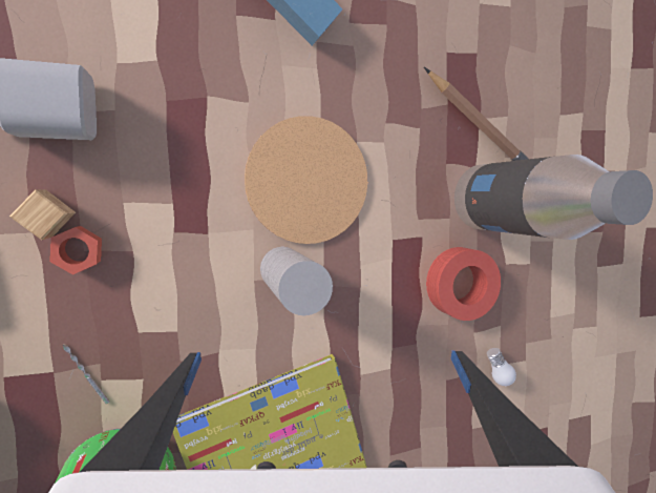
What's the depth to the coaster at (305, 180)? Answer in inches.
Around 12.4 inches

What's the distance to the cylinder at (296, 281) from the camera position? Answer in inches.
Around 9.8 inches

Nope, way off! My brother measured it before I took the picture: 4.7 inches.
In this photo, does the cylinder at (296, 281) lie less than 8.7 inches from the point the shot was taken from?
Yes

